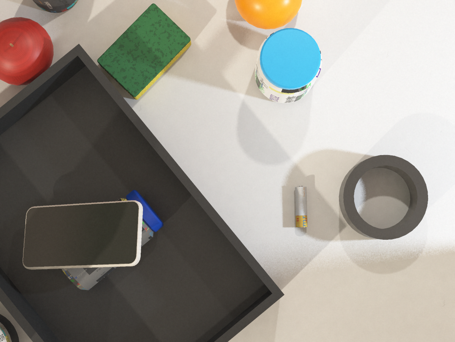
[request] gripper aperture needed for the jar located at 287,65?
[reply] Just about 2.8 inches.
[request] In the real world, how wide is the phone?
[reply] Probably around 3 inches.
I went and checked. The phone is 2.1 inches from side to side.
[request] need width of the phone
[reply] No need to estimate: it's 2.1 inches.
